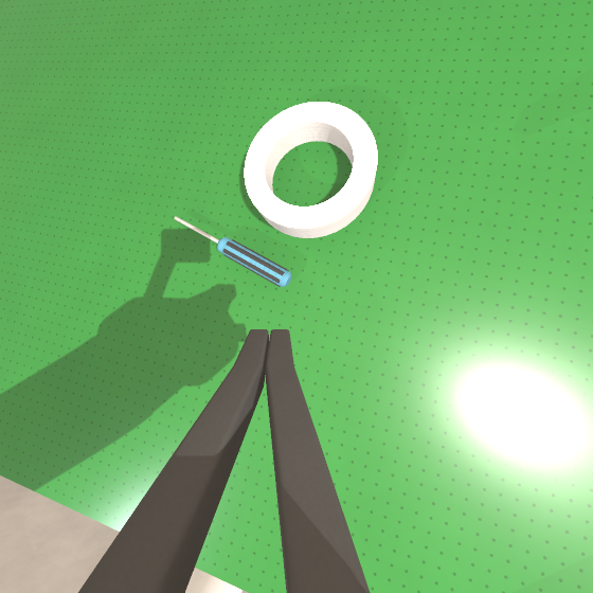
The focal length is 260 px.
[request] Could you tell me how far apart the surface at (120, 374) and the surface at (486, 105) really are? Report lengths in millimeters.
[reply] About 413 millimeters
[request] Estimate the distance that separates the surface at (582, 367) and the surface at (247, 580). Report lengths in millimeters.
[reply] About 306 millimeters
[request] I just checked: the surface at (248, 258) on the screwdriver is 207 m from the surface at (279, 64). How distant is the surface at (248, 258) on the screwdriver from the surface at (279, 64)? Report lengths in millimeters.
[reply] About 207 millimeters, going by the photo. Is 207 m a typo?
